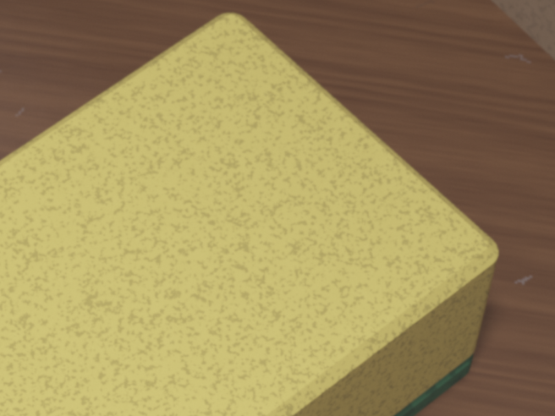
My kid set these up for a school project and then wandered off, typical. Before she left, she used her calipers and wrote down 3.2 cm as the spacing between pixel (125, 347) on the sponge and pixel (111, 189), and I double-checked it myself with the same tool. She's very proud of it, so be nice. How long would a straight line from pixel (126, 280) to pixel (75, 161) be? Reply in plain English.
Straight line: 2.6 cm.
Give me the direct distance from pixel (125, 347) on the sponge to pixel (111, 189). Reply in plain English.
It comes to 3.2 cm.
